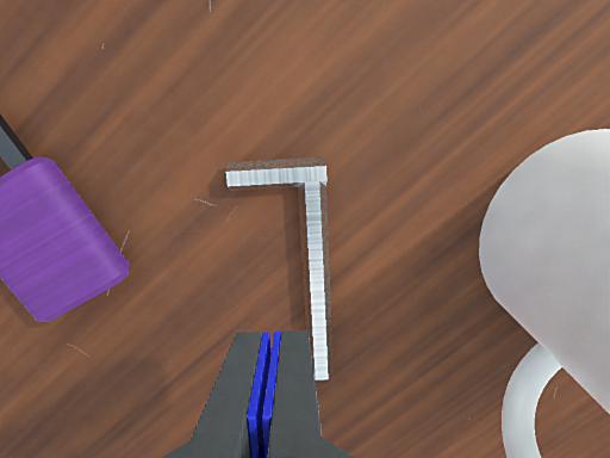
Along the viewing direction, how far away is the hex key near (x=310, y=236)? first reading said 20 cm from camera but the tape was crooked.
14.3 cm
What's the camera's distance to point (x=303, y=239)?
14.6 cm
